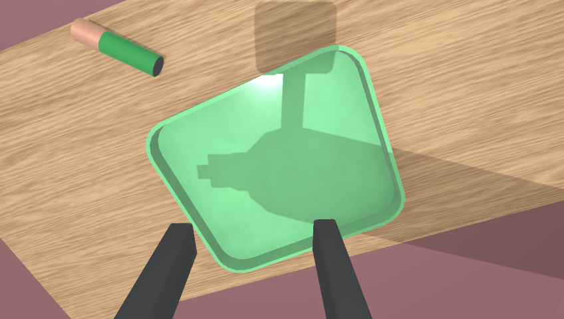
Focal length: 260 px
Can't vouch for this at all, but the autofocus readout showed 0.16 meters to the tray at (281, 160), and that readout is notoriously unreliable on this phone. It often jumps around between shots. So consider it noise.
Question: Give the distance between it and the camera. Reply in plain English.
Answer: The range from the camera to the tray at (281, 160) is 0.197 meters.

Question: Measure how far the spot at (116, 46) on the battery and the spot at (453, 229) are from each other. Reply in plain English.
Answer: The direct distance between the spot at (116, 46) on the battery and the spot at (453, 229) works out to 0.285 meters.

